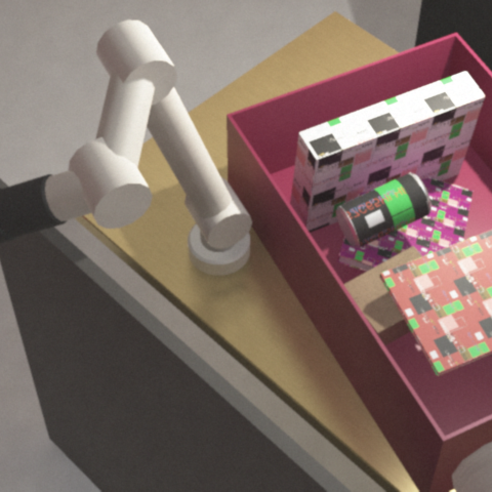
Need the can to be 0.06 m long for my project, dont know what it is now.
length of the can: 0.13 m
